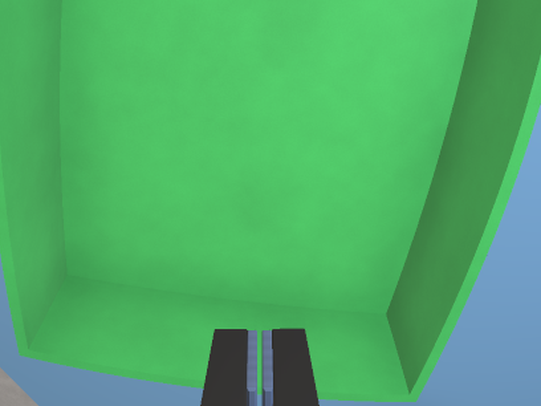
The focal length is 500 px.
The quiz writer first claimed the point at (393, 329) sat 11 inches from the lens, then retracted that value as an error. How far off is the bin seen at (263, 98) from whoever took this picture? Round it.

11 inches.

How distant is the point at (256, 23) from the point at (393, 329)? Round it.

8 inches.

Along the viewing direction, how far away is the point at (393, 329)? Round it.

13 inches.

